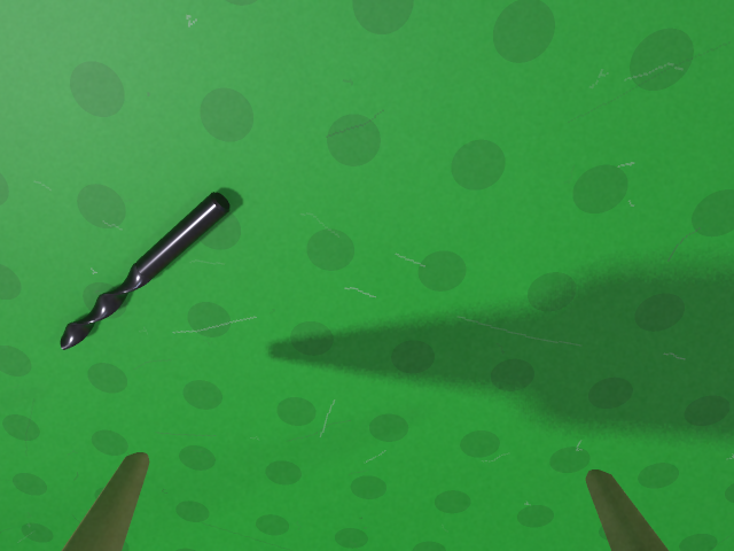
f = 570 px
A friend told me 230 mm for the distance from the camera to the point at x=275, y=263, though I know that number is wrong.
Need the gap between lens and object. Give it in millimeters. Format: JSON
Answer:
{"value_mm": 145}
